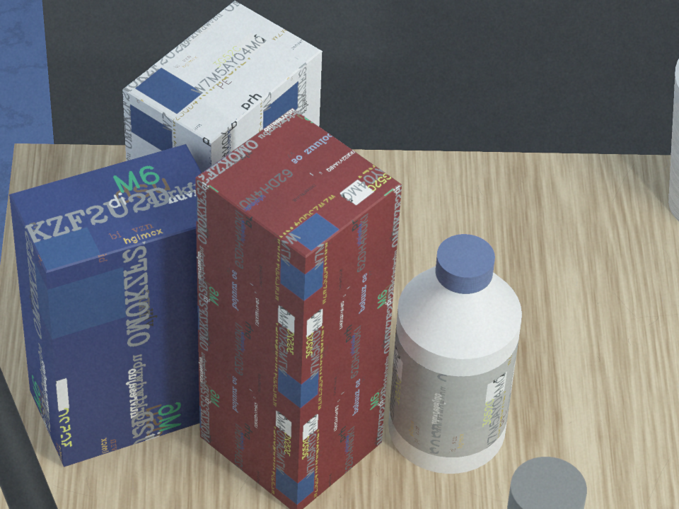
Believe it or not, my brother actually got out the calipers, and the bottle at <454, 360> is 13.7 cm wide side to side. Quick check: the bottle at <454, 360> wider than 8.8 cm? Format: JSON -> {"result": true}
